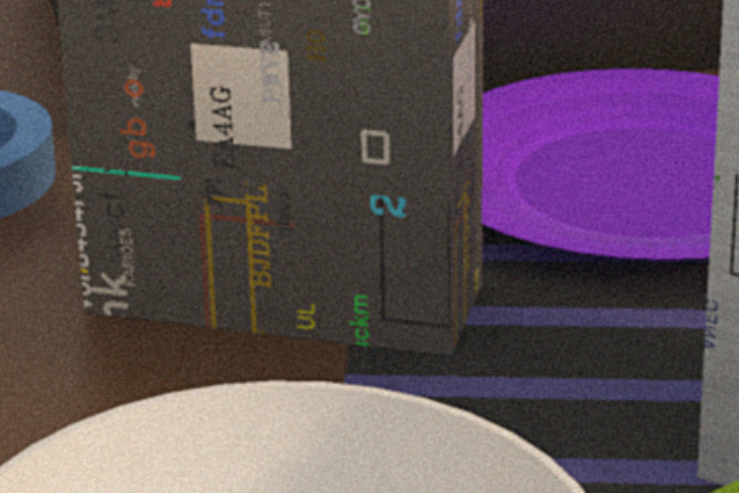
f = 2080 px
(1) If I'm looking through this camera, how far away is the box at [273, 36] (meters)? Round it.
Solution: 0.76 meters.
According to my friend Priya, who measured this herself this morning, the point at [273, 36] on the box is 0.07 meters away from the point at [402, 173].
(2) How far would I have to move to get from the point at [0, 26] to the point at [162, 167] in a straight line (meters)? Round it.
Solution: 0.37 meters.
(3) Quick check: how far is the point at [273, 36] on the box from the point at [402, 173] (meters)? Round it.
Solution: 0.07 meters.
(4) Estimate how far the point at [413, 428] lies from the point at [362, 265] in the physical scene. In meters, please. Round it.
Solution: 0.17 meters.
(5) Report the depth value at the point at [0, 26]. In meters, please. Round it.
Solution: 1.13 meters.
